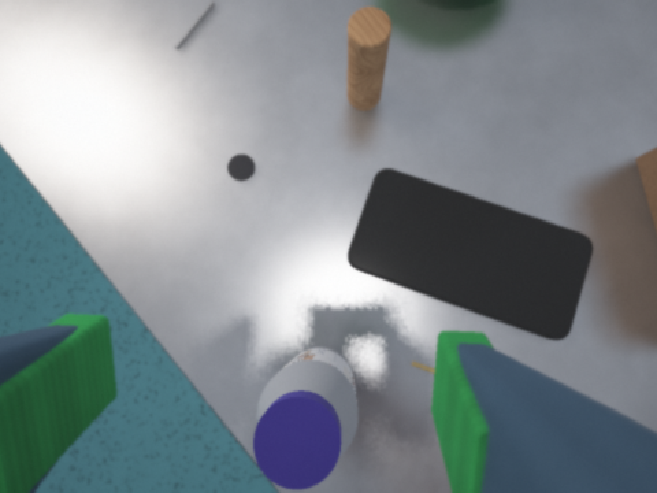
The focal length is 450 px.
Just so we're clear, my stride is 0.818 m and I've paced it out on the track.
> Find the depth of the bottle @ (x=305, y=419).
0.154 m.
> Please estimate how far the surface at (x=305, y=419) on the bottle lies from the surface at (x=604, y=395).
0.225 m.
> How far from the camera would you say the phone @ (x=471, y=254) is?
0.288 m.
